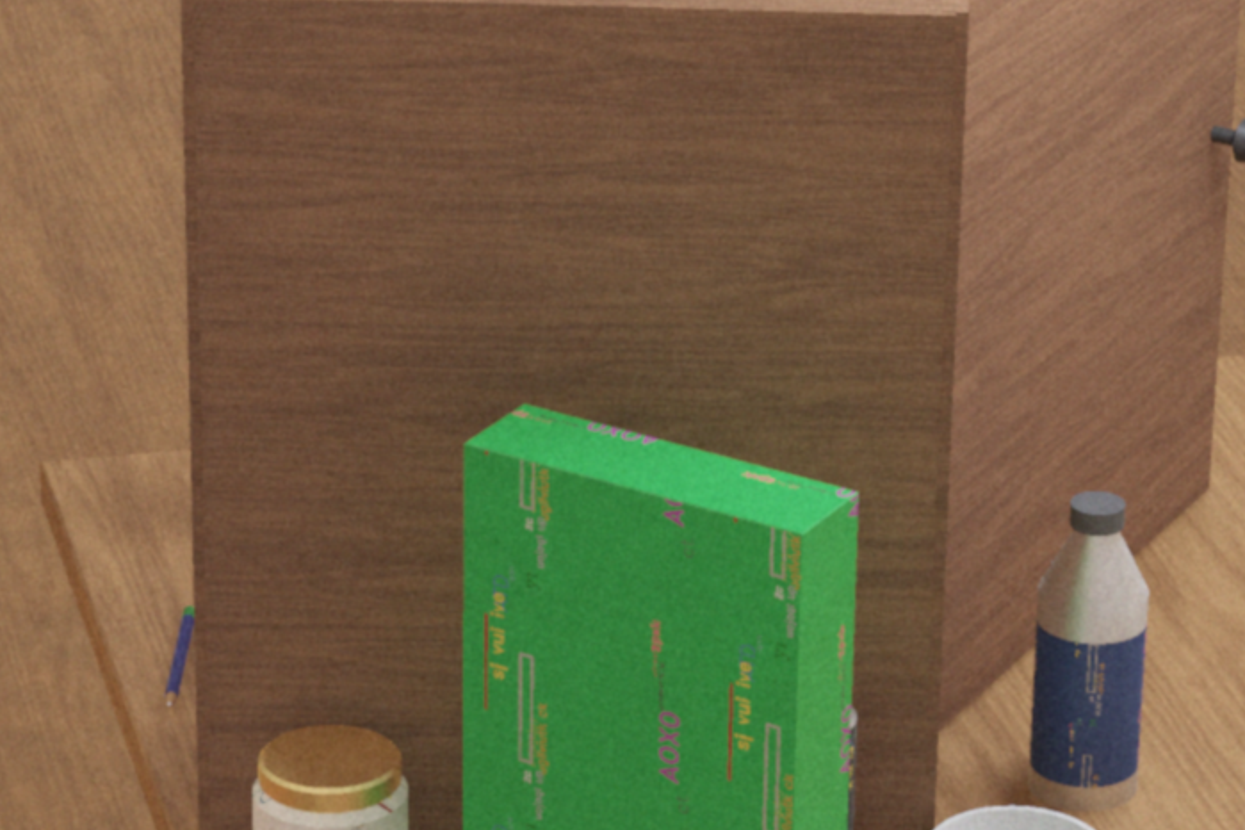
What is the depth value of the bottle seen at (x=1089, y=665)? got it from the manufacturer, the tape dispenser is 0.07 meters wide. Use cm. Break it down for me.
Physical size ~ 6.0 cm
Edges: (1036, 648), (1144, 654)
Size in pixels = sqrt((1144 - 1036)**2 + (654 - 648)**2) = 108 px
Focal length ~ 5570 px
Distance from the camera = focal length * physical size / size in pixels = 5570 * 6.0 / 108 = 309.4 cm
